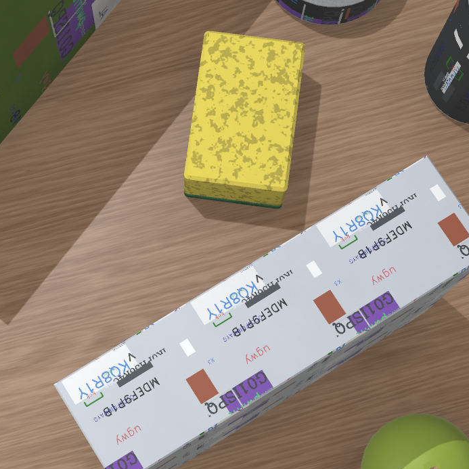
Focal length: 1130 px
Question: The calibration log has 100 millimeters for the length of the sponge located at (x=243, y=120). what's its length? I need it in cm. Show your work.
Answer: Real size = 10.0 cm, as given
Answer: 10.0 cm
